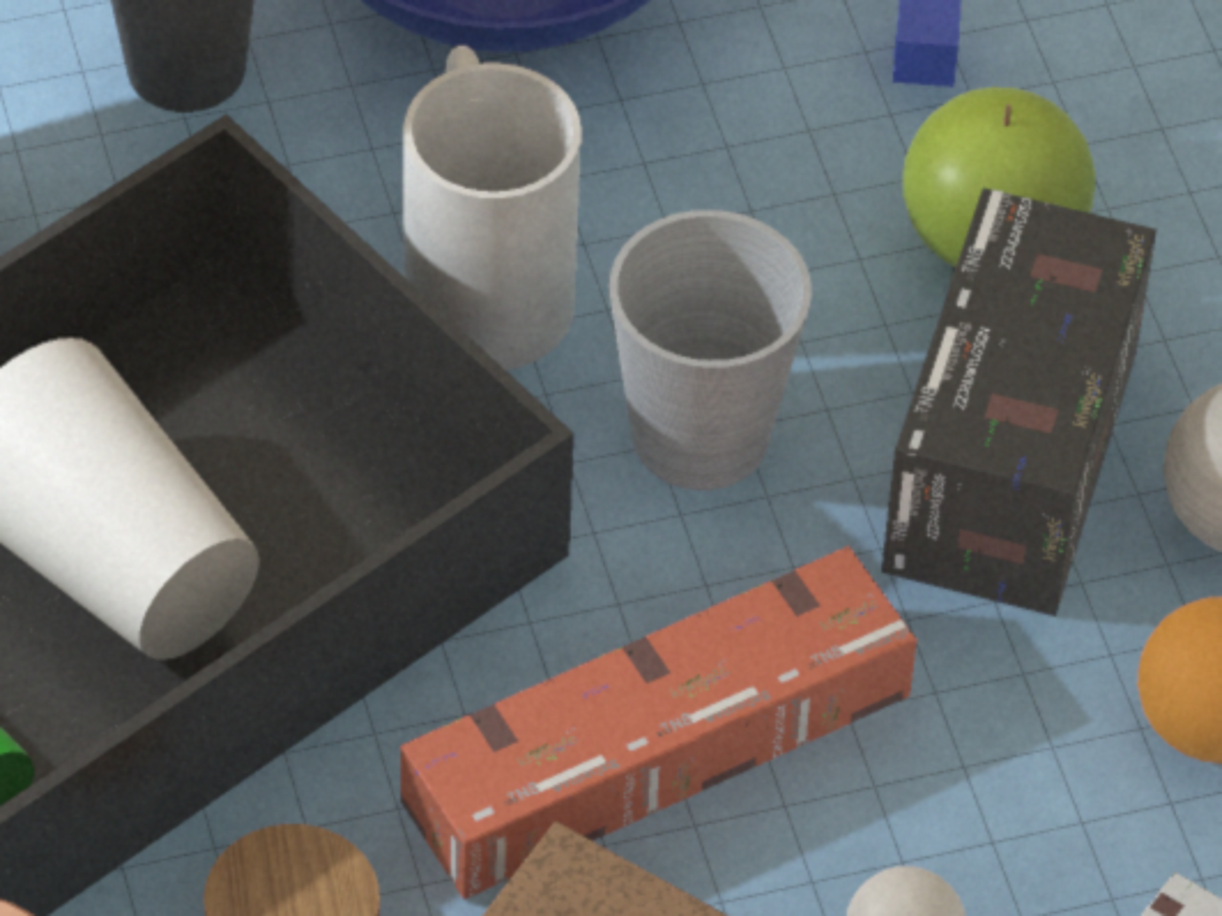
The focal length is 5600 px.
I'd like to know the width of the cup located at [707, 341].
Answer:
0.07 m
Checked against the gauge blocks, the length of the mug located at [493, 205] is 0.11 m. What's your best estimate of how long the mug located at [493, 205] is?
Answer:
0.11 m end to end.
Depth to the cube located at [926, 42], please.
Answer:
That's 2.17 m.
